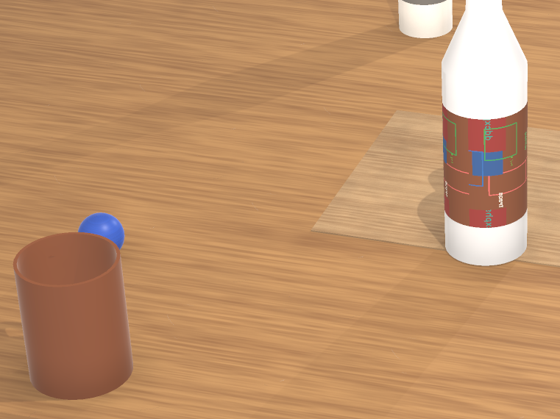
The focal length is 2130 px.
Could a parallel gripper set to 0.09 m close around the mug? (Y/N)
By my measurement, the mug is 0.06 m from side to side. Y
